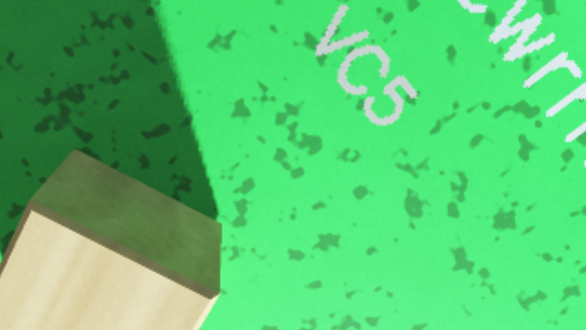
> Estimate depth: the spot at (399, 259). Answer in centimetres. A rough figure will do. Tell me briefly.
Roughly 16 centimetres.
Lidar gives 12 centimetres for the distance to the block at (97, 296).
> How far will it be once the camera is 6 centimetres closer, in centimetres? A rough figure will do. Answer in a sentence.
Going by the figure you gave, it's 6 centimetres.
